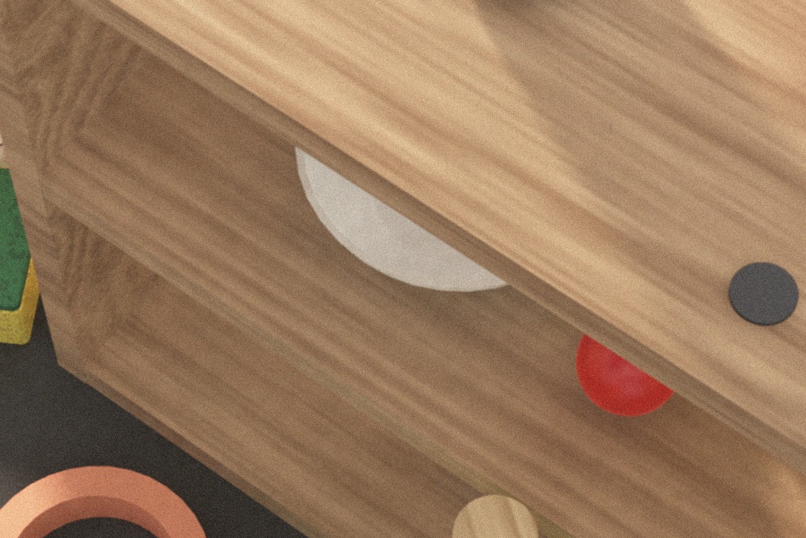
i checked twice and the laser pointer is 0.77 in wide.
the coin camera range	31 in
